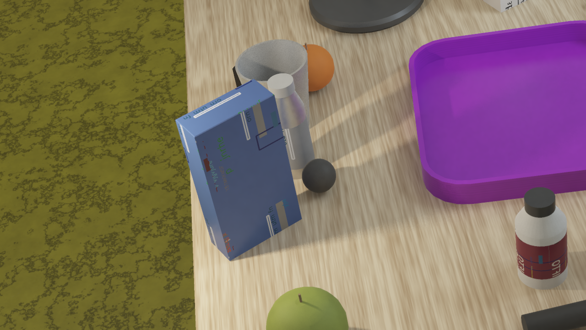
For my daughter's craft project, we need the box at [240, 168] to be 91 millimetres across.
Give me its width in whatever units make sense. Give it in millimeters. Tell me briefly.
Close to 106 millimetres.

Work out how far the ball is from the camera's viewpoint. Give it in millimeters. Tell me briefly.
Looks like 1303 millimetres.

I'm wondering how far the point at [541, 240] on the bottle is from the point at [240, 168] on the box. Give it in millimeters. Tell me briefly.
Looks like 321 millimetres.

